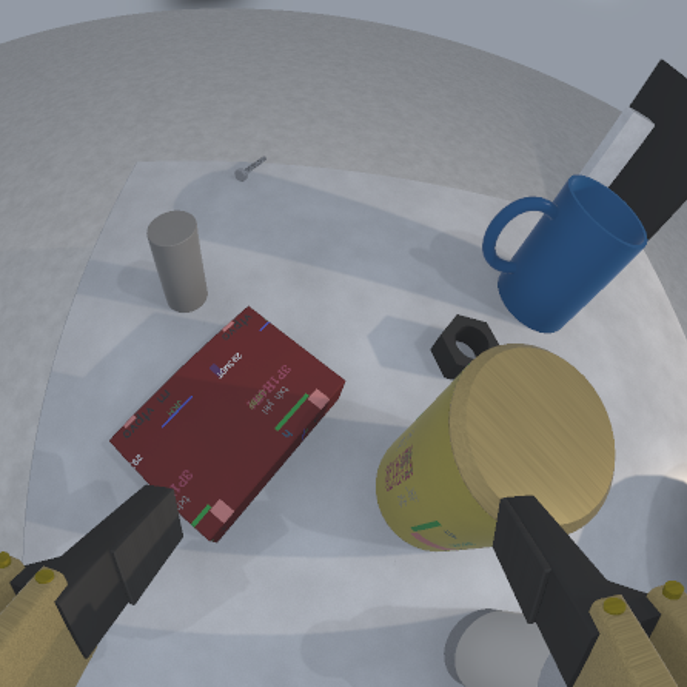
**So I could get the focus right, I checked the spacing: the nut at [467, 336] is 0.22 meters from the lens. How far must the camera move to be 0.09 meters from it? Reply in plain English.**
Going by the figure you gave, it's 0.13 meters.

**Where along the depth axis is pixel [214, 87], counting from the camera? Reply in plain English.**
Along the camera's viewing axis, pixel [214, 87] is 1.653 meters out.

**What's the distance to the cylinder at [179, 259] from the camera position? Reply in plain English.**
The camera sees the cylinder at [179, 259] at a depth of 0.17 meters.

